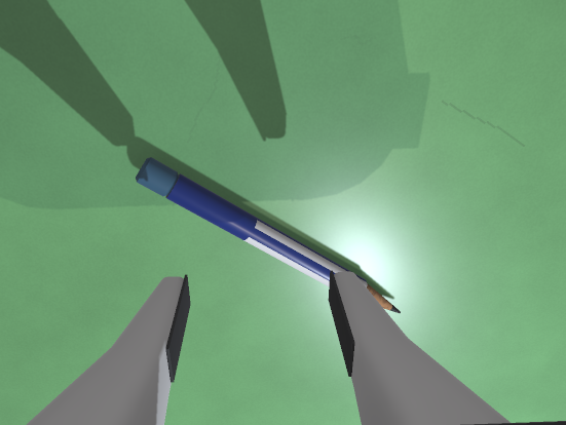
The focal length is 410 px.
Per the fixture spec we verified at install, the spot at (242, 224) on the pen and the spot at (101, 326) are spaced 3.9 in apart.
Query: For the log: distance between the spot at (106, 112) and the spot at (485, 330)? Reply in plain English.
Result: I get 8.7 in.
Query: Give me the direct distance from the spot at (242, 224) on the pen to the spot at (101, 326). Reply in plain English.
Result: No need to estimate: it's 3.9 in.
